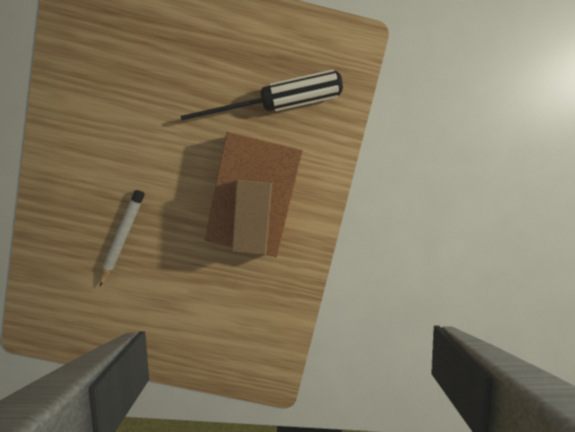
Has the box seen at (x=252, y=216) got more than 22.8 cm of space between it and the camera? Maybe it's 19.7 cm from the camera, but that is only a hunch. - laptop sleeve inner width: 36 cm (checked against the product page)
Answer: yes
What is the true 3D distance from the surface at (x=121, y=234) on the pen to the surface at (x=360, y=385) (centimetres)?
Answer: 29.4
